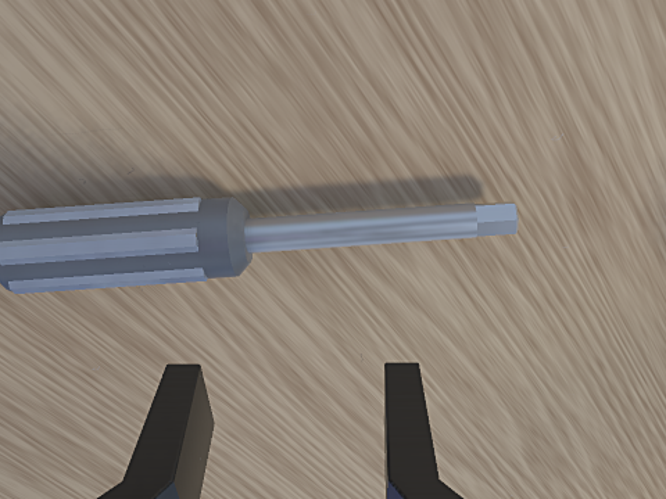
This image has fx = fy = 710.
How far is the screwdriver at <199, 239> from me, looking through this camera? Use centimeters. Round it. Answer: approx. 17 cm
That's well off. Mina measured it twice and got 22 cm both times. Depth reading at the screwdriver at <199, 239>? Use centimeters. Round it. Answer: 22 cm
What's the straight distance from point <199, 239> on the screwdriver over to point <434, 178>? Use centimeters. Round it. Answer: approx. 8 cm
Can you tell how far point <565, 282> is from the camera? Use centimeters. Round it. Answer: approx. 26 cm
